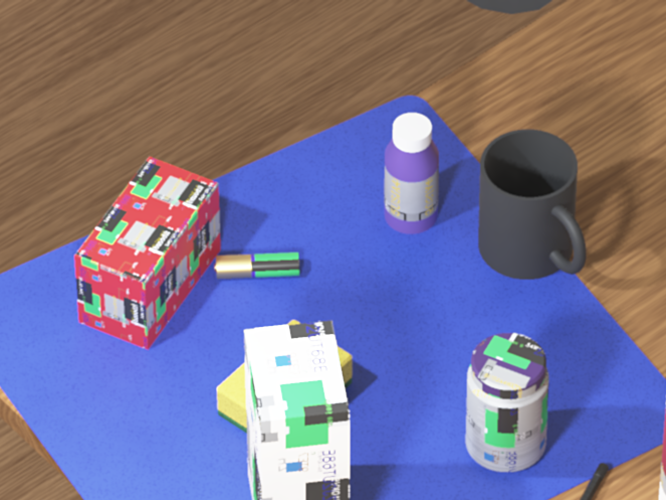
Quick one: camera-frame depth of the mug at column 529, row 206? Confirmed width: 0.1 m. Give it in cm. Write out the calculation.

Real span ≈ 10.0 cm (given)
Opposite edges: (479, 209), (575, 199)
Apparent span = sqrt((575 - 479)^2 + (209 - 199)^2) = 97 px
Focal length ≈ 4740 px
Depth = focal length * real span / apparent span = 4740 * 10.0 / 97 = 488.7 cm
